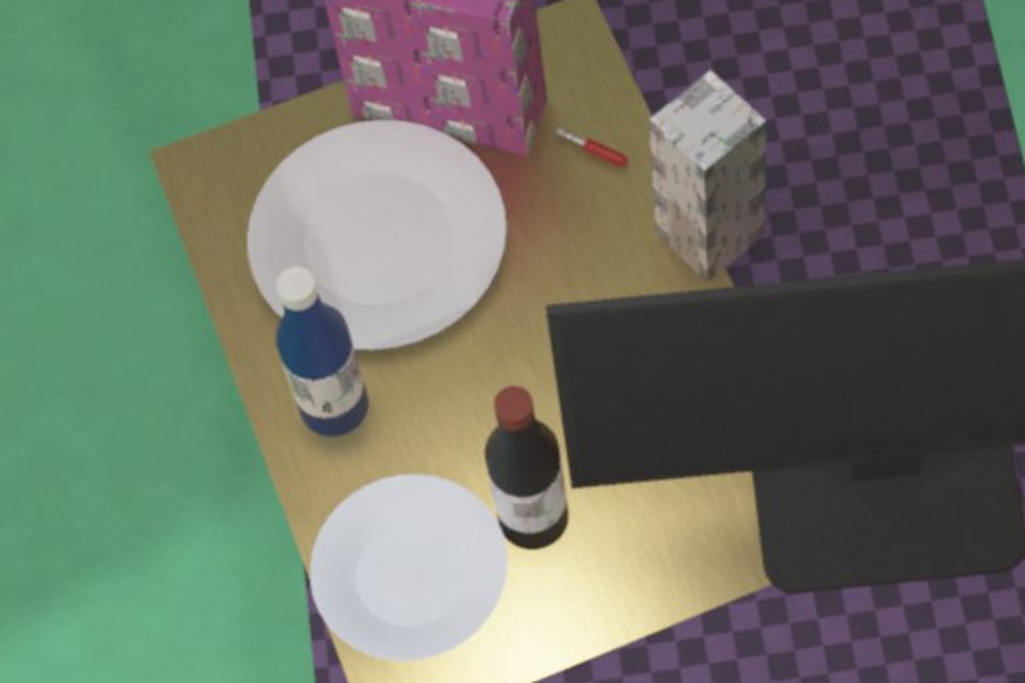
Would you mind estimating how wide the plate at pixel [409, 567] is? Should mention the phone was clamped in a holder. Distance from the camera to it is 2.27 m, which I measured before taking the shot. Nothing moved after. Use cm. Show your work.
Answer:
Distance from the camera ≈ 227.0 cm (as stated)
Opposite edges: (339, 637), (478, 498)
Size in the image = √((478 − 339)² + (637 − 498)²) = 197 px
Focal length ≈ 2740 px
Physical size = distance from the camera × size in the image / focal length = 227.0 × 197 / 2740 = 16.3 cm
